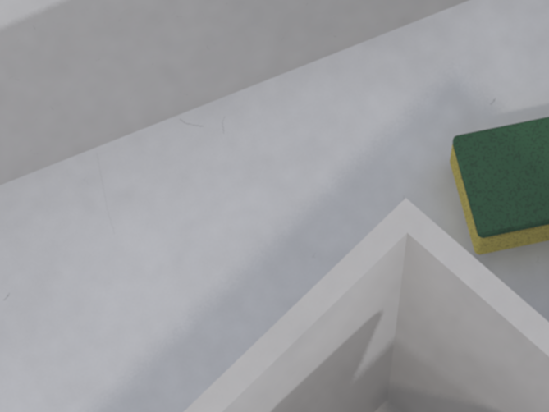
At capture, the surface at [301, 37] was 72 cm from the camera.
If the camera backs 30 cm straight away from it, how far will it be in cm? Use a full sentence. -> That would be 102 cm.
